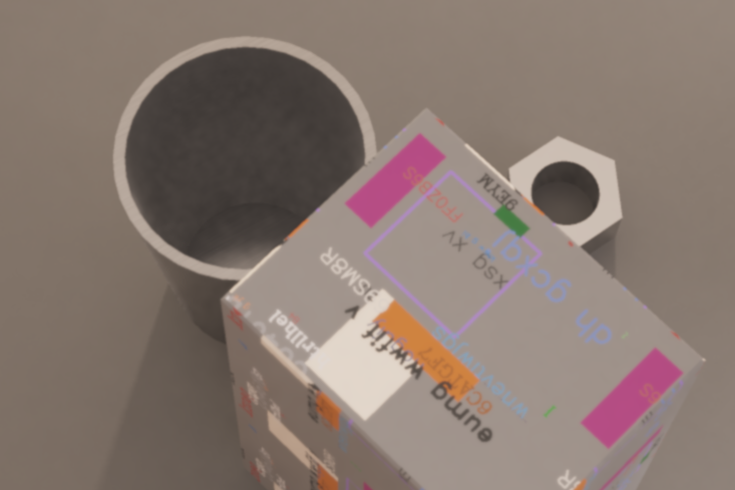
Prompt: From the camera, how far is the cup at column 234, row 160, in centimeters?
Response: 66.5 centimetres

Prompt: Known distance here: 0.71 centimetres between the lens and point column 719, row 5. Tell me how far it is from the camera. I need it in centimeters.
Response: It looks closer to 72 centimetres, so I'd double-check that 0.71 centimetres.

